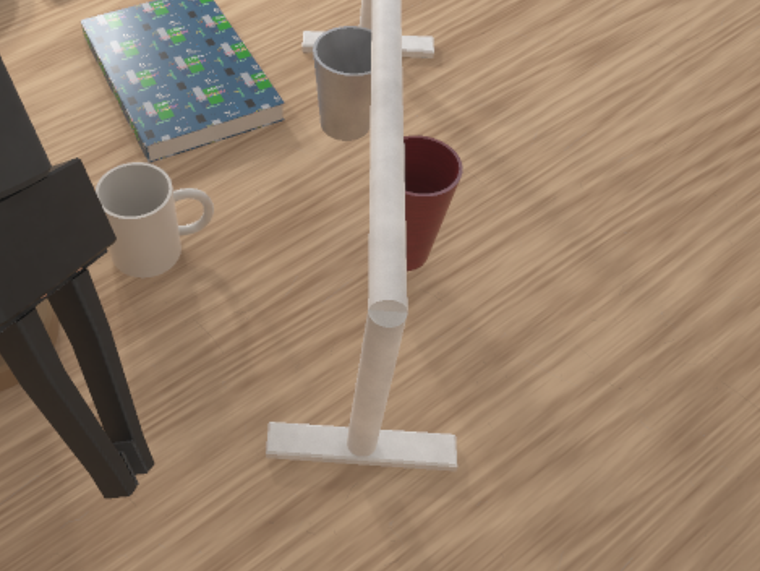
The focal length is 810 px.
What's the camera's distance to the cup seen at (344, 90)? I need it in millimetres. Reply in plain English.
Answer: The camera is separated from the cup seen at (344, 90) by 736 mm.
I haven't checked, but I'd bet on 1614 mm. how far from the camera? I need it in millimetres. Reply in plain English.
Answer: The depth of the cup seen at (344, 90) is 736 mm.
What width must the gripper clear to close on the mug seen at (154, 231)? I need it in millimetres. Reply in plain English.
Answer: The mug seen at (154, 231) has a width of 98 mm.
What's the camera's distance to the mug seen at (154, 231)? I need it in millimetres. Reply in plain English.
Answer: The mug seen at (154, 231) is at a depth of 755 mm.
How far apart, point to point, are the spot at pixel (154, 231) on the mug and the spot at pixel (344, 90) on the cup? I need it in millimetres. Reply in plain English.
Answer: The vector from the spot at pixel (154, 231) on the mug to the spot at pixel (344, 90) on the cup has a length of 216 mm.
